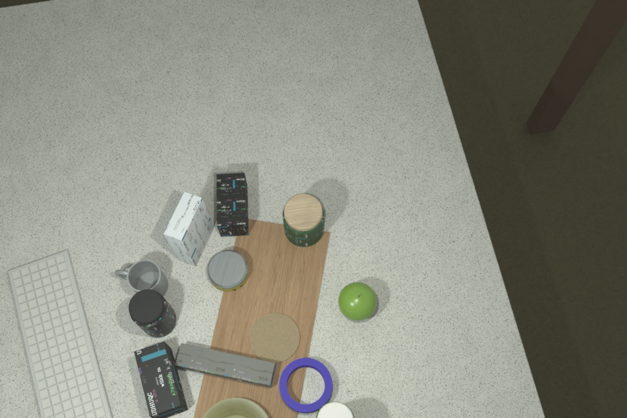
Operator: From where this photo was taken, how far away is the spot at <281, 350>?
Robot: 1.39 meters
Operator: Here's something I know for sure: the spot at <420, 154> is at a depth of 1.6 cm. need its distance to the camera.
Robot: 1.6 cm can't be right. It looks like about 1.57 meters.
